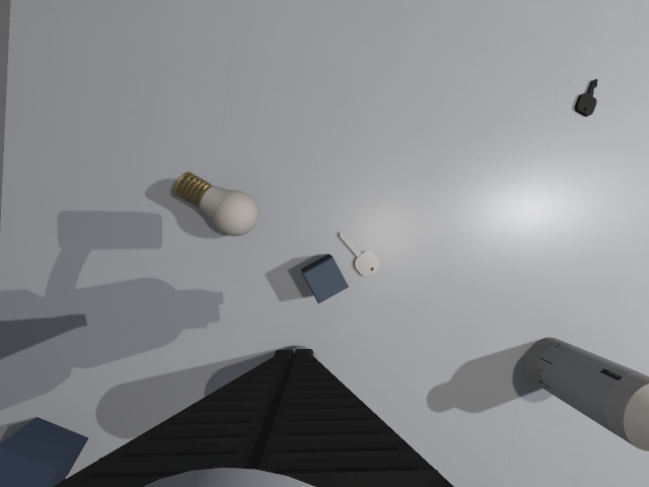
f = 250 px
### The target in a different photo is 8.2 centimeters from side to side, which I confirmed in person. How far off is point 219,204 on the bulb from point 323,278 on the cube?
11.5 centimeters

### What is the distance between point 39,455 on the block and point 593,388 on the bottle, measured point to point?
51 centimeters

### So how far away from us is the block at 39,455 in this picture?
22.3 centimeters

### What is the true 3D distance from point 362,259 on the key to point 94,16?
34.9 centimeters

